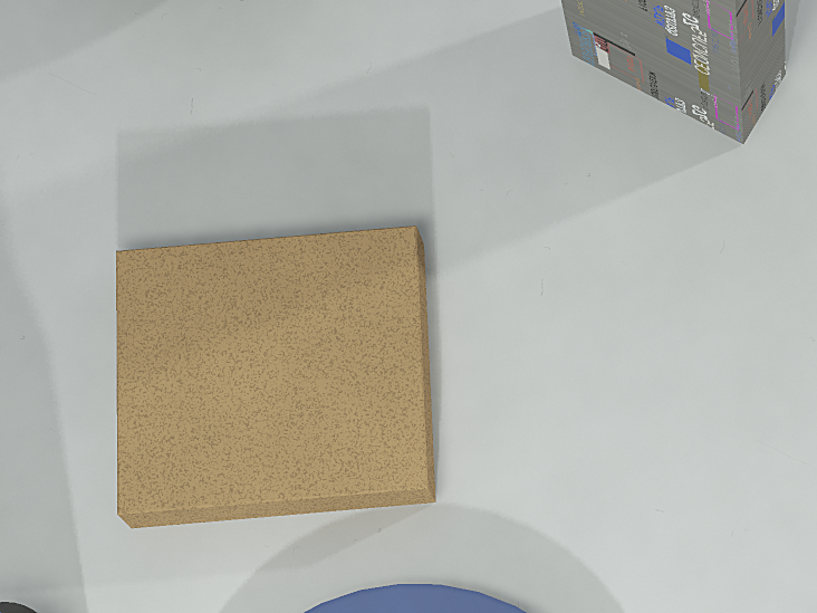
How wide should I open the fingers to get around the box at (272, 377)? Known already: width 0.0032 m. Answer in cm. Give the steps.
0.0032 m can't be right, so I'll go by the picture.
Depth ≈ 121.7 cm
Edge pixels: (117, 390), (428, 363)
Apparent size = √((428 - 117)² + (390 - 363)²) = 312 px
Focal length ≈ 2770 px
Physical size = depth · apparent size / focal length = 121.7 · 312 / 2770 = 13.7 cm
